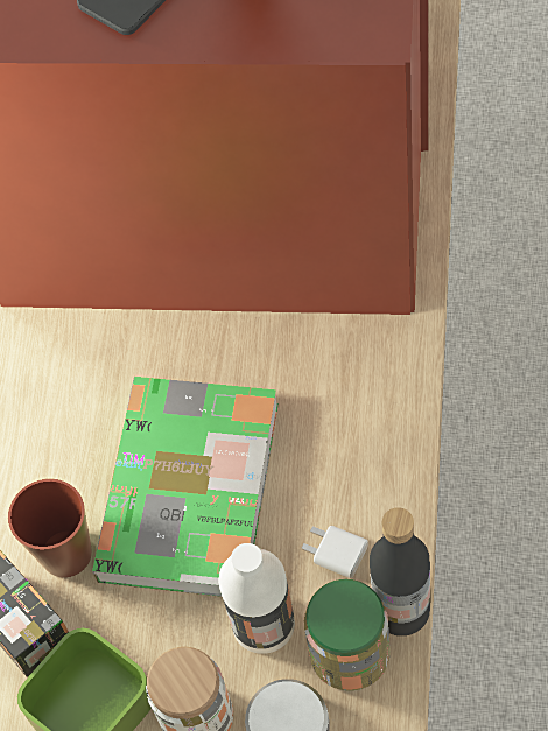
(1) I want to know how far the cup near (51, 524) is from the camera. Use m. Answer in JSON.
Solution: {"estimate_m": 1.82}
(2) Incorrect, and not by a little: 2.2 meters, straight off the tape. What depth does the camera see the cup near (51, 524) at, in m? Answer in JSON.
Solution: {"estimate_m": 2.2}
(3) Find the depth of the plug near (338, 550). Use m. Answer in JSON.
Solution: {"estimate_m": 2.16}
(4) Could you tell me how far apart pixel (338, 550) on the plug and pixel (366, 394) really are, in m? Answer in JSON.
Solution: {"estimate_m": 0.24}
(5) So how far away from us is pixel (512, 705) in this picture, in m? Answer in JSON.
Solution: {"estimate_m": 3.03}
